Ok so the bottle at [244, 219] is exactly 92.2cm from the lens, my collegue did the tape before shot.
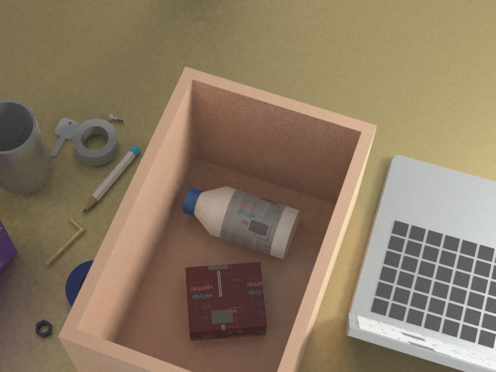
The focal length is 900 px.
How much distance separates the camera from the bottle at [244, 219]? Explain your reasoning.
Distance from the camera = 92.2 cm, as given
There's nothing to calculate: the depth is 92.2 cm.
